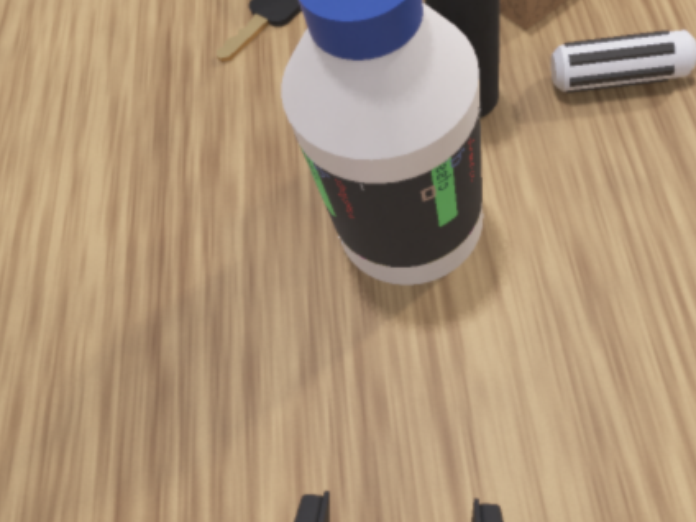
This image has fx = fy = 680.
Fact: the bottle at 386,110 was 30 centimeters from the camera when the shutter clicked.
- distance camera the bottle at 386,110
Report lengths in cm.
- 30 centimeters.
